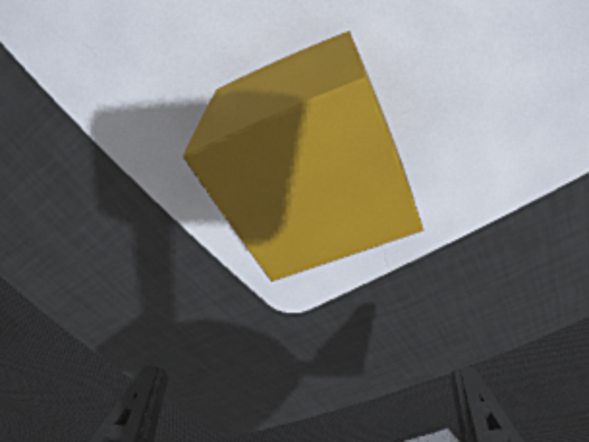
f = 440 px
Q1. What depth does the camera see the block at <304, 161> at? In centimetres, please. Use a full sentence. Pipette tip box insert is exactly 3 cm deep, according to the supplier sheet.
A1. The block at <304, 161> has a depth from the camera of 9.2 cm.

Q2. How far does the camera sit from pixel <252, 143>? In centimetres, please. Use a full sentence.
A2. The camera sees pixel <252, 143> at a depth of 9 cm.

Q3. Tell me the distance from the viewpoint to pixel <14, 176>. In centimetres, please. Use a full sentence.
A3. Along the camera's viewing axis, pixel <14, 176> is 14.5 cm out.

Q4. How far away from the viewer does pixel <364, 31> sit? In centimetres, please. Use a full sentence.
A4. The distance from the camera to pixel <364, 31> is 11.3 cm.

